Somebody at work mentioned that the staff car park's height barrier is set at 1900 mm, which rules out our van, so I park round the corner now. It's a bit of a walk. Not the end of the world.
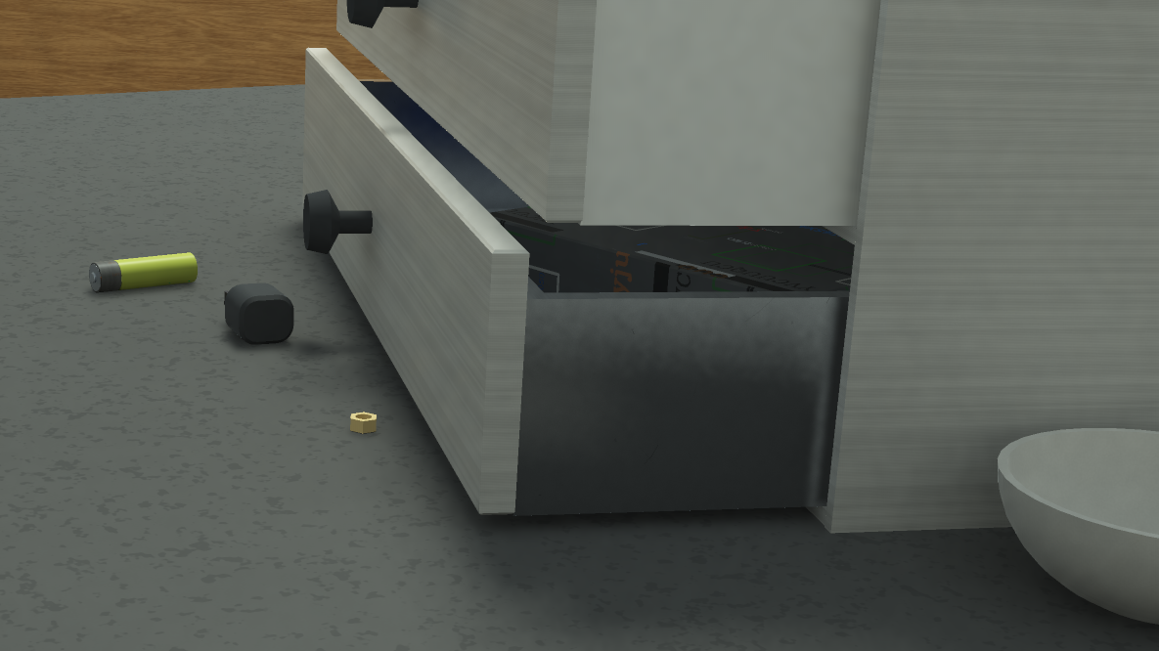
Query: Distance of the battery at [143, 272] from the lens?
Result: 906 mm
